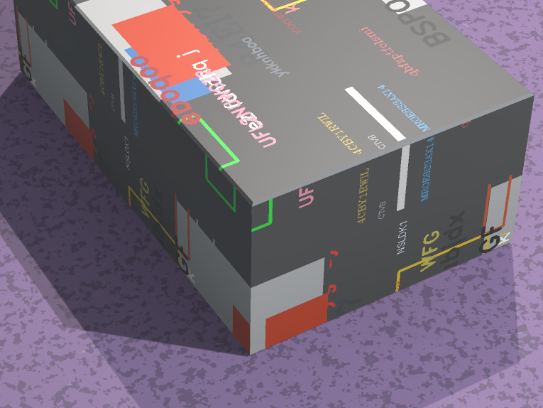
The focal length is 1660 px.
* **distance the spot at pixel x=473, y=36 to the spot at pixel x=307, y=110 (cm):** 15.5
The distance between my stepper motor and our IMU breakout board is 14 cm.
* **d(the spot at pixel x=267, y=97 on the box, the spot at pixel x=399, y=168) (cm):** 4.6
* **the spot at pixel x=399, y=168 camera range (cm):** 49.6
